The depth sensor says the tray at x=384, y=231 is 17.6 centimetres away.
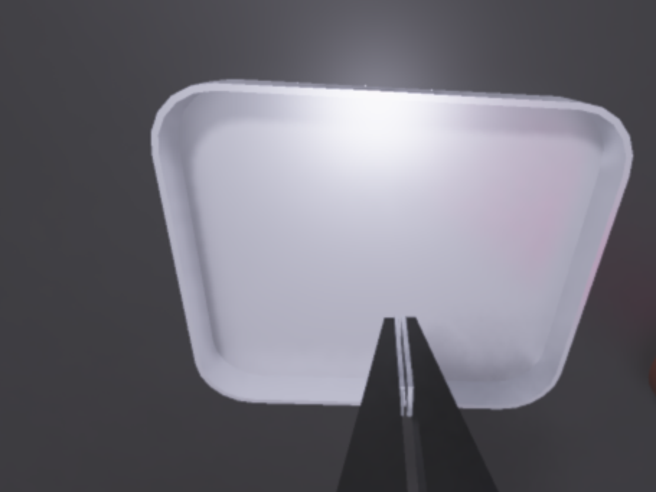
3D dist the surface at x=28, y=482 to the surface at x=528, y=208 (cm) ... 37.4
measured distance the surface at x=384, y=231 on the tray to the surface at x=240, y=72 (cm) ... 9.1
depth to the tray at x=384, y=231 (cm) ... 17.6
